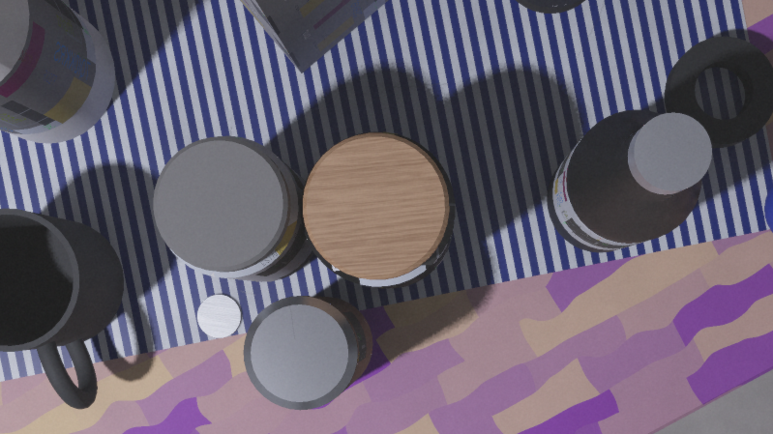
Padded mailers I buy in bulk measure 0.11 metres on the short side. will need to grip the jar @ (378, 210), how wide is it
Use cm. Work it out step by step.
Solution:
Depth ≈ 59.7 cm
Edges: (302, 196), (454, 222)
Apparent span = sqrt((454 - 302)^2 + (222 - 196)^2) = 154 px
Focal length ≈ 1290 px
Actual span = depth * apparent span / focal length = 59.7 * 154 / 1290 = 7.1 cm
